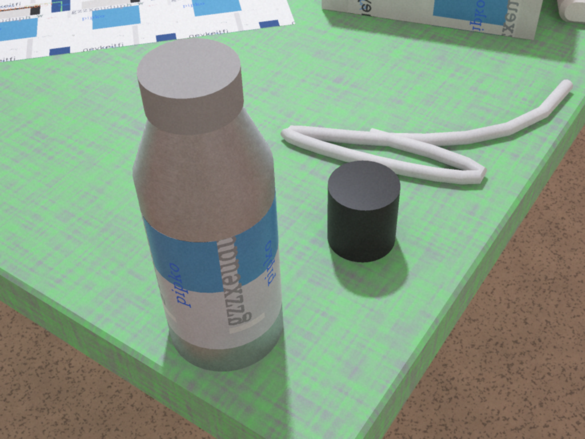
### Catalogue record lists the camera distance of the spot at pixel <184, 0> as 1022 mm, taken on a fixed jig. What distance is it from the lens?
1022 mm.

